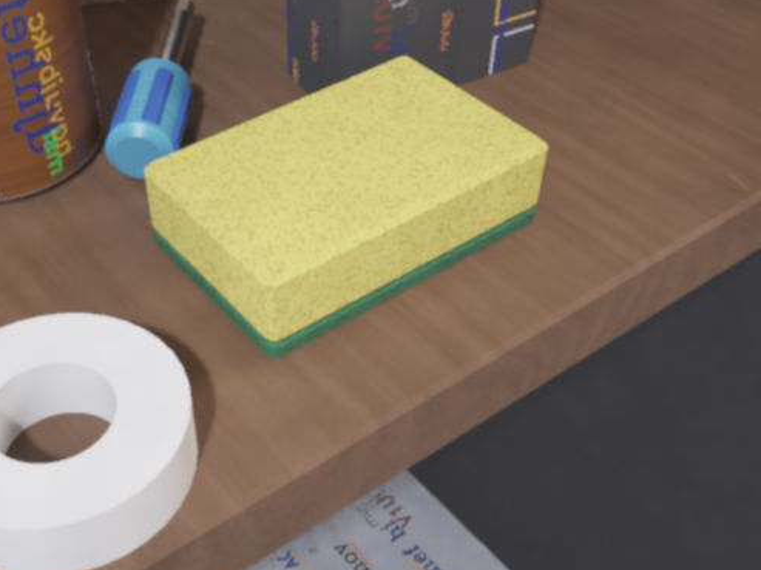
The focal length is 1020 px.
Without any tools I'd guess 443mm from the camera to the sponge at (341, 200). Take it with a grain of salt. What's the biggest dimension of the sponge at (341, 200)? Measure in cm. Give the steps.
Distance ≈ 30.4 cm
Opposite edges: (187, 275), (493, 111)
Size in pixels = √((493 - 187)² + (275 - 111)²) = 347 px
True size = distance · size in pixels / focal length = 30.4 · 347 / 1020 = 10.3 cm
